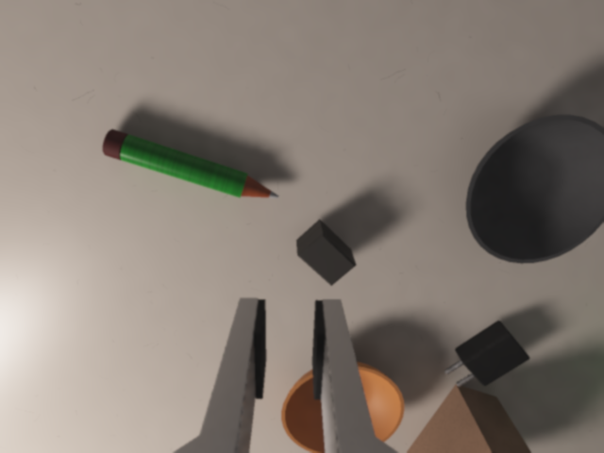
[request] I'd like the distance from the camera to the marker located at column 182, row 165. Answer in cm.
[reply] 25.4
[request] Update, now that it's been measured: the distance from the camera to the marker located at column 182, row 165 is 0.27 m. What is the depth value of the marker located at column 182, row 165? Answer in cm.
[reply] 27
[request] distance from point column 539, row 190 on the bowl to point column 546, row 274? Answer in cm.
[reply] 8.1
